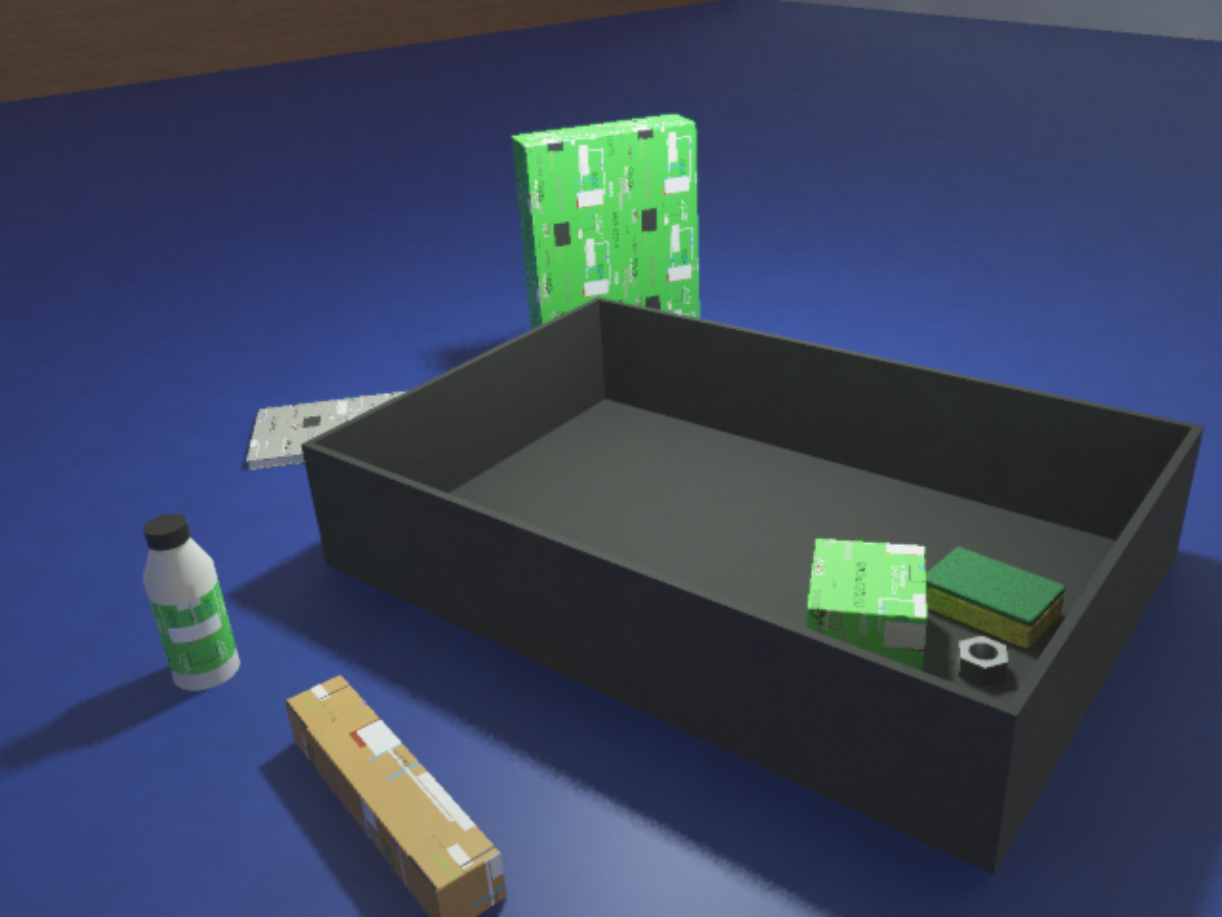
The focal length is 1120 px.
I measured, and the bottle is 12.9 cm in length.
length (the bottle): 12.9 cm
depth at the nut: 74.6 cm
